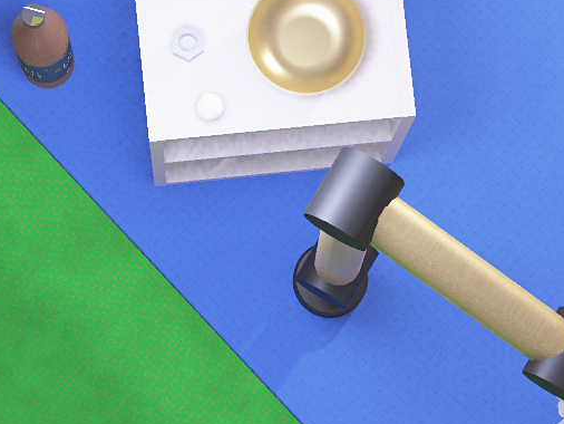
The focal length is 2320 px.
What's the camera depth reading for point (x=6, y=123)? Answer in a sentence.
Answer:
The range from the camera to point (x=6, y=123) is 420 cm.
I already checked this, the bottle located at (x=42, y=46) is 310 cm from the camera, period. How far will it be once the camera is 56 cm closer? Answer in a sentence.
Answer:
It works out to 254 cm.
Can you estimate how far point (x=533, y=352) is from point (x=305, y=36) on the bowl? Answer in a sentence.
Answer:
The straight-line distance between point (x=305, y=36) on the bowl and point (x=533, y=352) is 56 cm.
